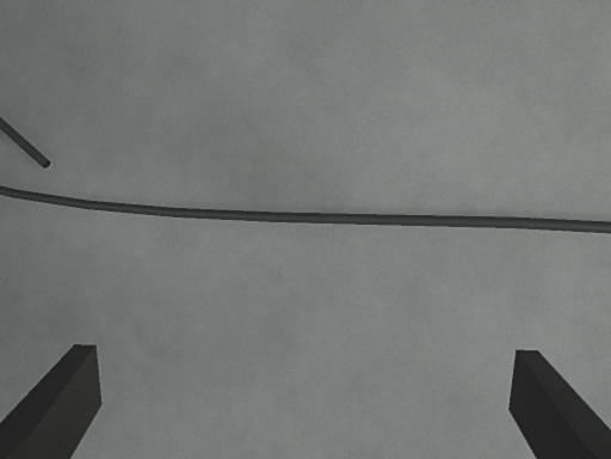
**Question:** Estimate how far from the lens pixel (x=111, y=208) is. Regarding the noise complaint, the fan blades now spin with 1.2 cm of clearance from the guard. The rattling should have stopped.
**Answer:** 22 cm

